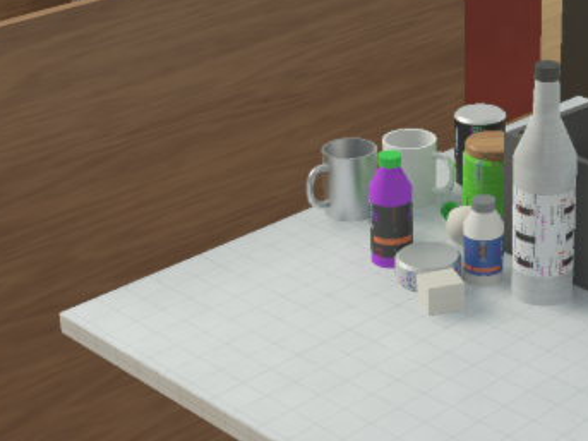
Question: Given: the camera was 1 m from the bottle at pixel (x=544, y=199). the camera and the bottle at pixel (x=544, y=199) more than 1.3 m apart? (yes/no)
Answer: no

